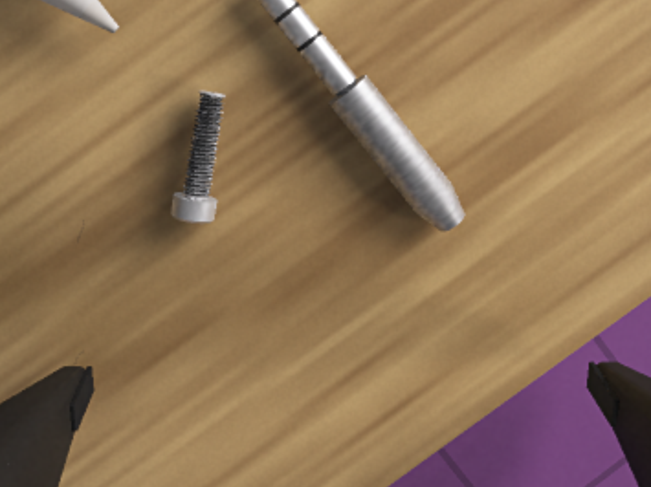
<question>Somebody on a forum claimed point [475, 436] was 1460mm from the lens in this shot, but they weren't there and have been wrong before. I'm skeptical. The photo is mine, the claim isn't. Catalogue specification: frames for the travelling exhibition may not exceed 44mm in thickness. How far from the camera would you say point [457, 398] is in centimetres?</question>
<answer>19.2 cm</answer>
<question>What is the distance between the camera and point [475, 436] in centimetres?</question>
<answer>19.6 cm</answer>
